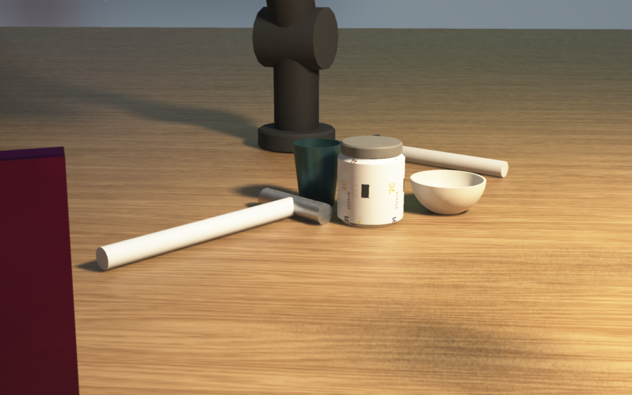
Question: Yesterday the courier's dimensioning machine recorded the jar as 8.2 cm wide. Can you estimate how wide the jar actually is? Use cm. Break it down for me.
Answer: Actual size = 8.2 cm (as stated)
Answer: 8.2 cm
